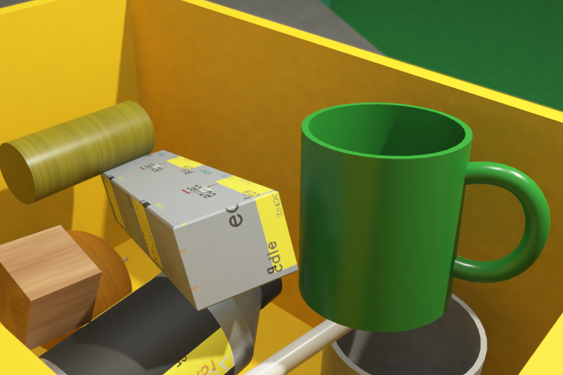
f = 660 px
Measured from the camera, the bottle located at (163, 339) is 0.286 m away.
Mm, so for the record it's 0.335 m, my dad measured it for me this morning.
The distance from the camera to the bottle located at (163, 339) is 0.335 m.
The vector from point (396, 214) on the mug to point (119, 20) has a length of 0.343 m.
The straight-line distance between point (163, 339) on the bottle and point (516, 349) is 0.24 m.
